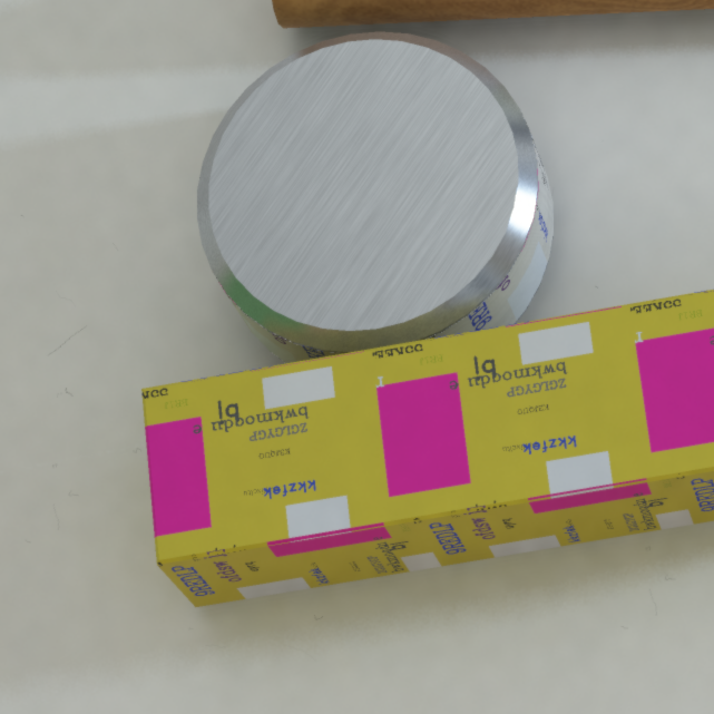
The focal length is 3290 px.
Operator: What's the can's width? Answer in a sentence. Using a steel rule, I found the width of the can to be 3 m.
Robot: About 3 inches, going by the photo. Is 3 m a typo?
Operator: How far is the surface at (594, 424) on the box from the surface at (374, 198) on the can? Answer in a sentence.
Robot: I'd say 3 inches.
